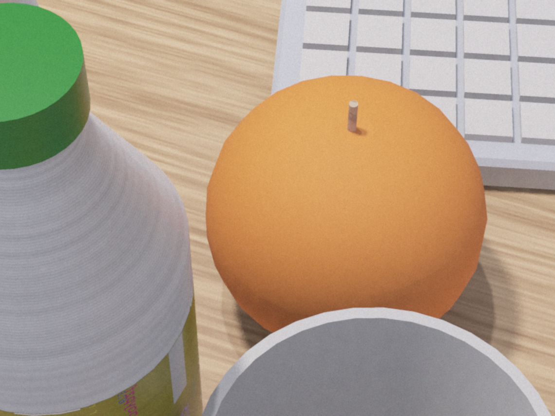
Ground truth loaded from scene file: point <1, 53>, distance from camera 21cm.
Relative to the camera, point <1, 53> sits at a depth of 21cm.
